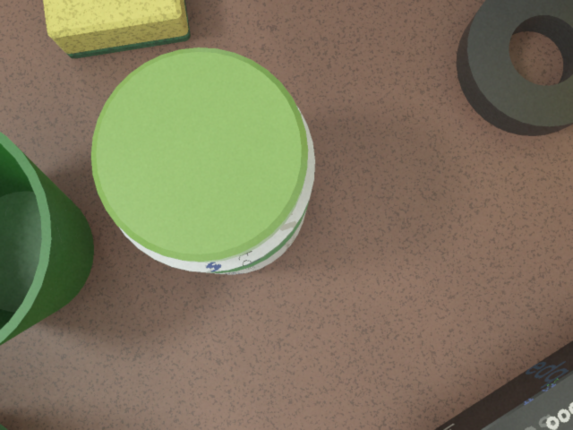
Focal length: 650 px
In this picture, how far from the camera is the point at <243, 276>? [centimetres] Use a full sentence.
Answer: In camera coordinates, the point at <243, 276> has a depth of 29.4cm.
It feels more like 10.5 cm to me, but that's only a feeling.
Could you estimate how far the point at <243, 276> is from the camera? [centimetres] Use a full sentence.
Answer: The range from the camera to the point at <243, 276> is 29.4cm.
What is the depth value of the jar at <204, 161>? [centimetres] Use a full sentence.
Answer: The camera sees the jar at <204, 161> at a depth of 18.4cm.
